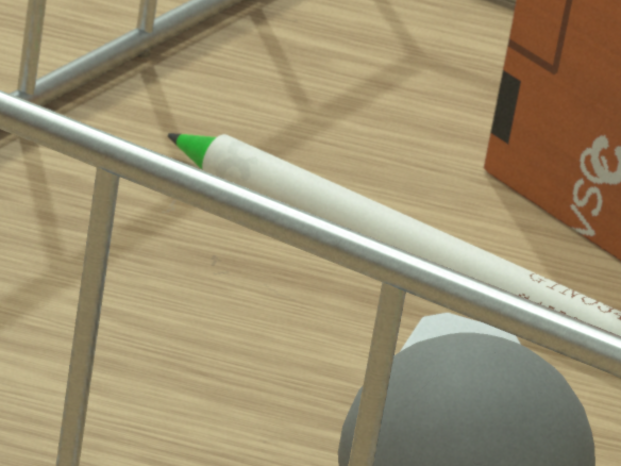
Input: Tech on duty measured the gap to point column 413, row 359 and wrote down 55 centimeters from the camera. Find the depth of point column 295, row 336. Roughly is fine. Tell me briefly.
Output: It's 63 centimeters away.
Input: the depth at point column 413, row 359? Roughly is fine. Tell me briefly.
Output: The depth is 55 centimeters.
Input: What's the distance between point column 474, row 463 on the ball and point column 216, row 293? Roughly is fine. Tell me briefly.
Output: It comes to 12 centimeters.
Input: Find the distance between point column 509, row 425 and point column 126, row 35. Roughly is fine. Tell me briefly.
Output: Straight line: 22 centimeters.
